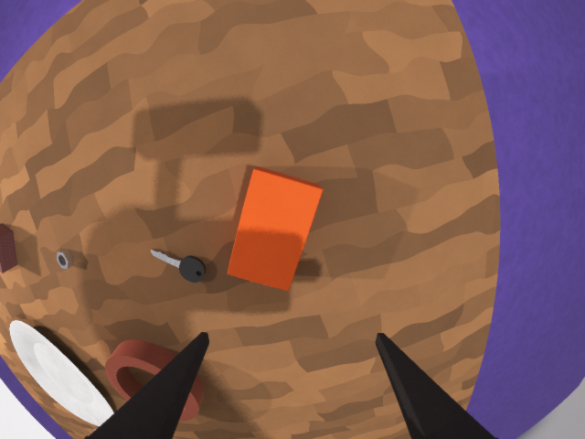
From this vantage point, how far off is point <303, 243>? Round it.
14 centimetres
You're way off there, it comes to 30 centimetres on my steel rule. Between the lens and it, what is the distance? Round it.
30 centimetres
